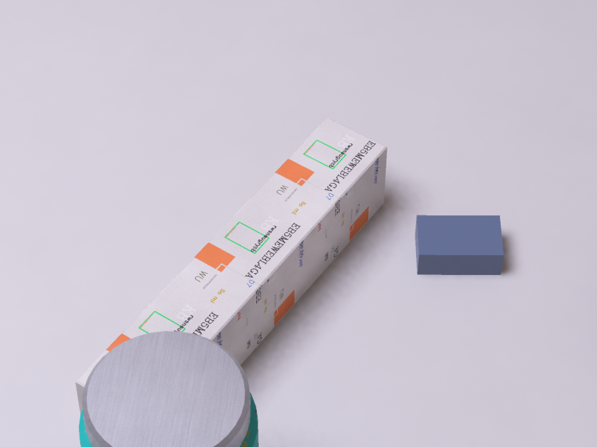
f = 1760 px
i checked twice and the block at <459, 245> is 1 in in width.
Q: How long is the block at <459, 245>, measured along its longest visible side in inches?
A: approx. 1.4 in
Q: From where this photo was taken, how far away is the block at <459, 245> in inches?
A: approx. 28.9 in
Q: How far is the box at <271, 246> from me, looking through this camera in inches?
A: approx. 27.7 in
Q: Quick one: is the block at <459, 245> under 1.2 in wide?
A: yep
